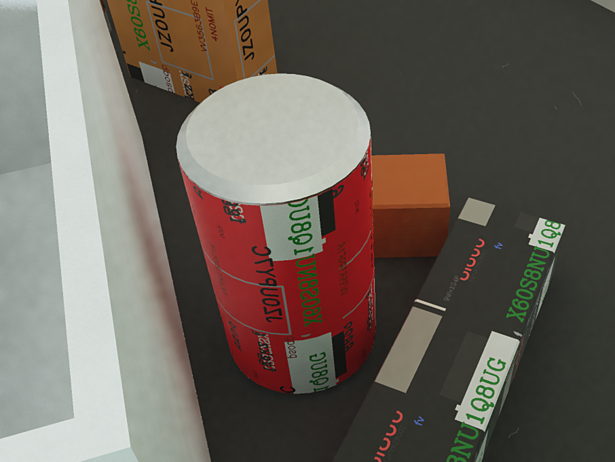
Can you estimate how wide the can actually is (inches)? roughly 2.5 inches
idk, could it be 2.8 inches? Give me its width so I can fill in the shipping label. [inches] roughly 2.5 inches
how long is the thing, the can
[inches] roughly 5.2 inches
